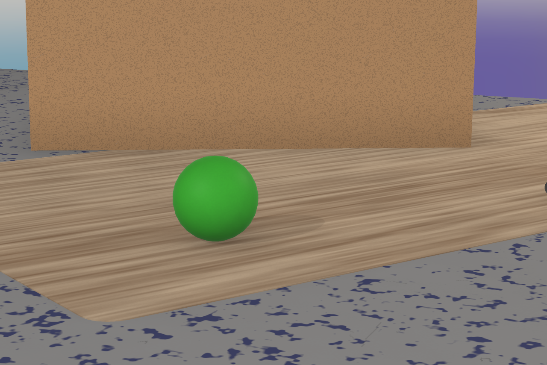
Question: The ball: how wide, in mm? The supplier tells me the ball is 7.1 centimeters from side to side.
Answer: The answer is 71 millimetres.

